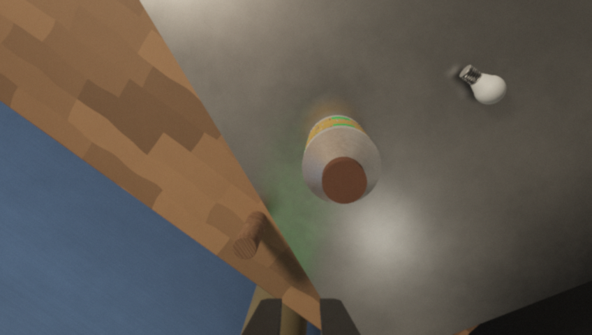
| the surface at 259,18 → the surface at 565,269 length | 42 cm |
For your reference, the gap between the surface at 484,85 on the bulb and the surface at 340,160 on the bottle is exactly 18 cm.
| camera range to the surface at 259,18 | 33 cm |
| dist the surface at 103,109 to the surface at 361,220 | 30 cm |
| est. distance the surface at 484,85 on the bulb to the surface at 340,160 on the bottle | 18 cm |
